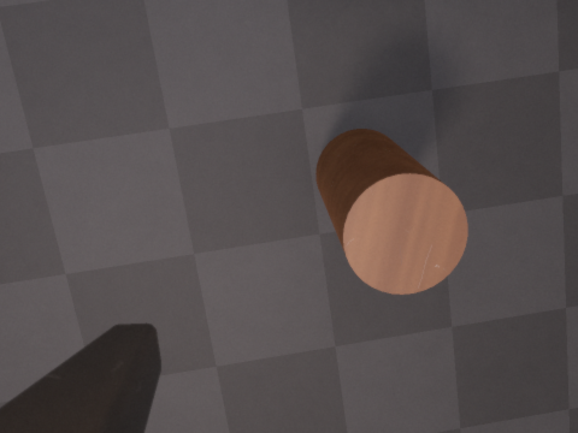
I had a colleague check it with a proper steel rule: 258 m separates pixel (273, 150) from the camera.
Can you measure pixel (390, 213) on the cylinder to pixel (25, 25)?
about 147 mm
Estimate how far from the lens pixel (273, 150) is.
About 258 mm, going by the photo. Is 258 m a typo?
